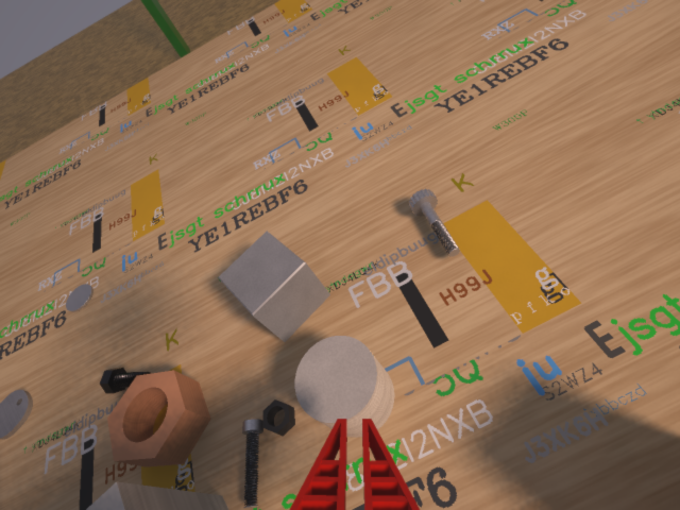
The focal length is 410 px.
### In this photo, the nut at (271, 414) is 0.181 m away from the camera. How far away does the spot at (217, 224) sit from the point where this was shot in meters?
0.268 m

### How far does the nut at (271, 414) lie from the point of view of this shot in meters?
0.181 m

